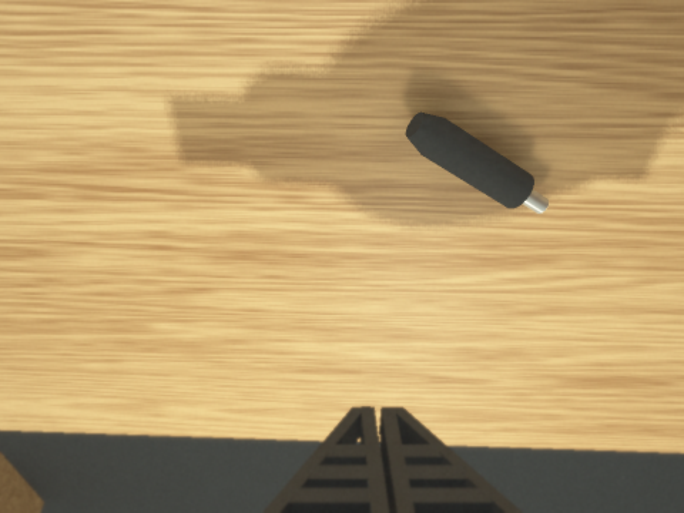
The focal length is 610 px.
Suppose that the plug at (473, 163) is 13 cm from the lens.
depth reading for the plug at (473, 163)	13 cm
